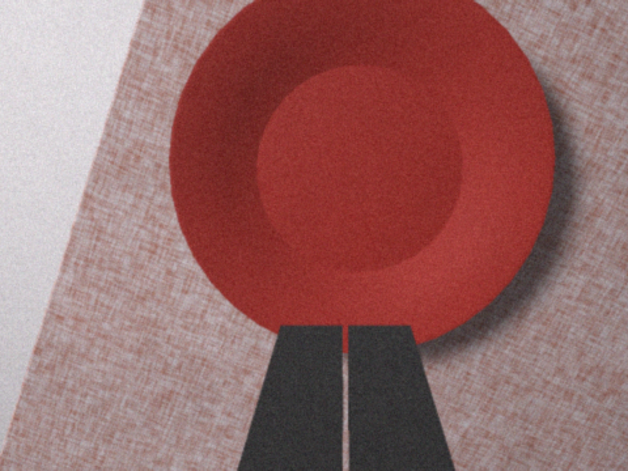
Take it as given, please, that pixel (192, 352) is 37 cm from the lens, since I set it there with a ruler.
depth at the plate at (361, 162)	33 cm.
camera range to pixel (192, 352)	37 cm.
